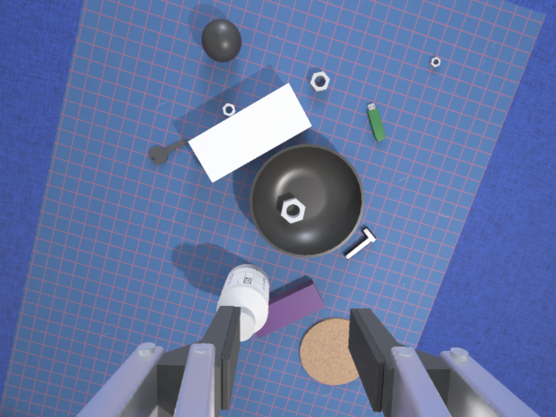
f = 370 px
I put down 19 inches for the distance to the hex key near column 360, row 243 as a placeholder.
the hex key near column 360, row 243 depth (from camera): 18 inches
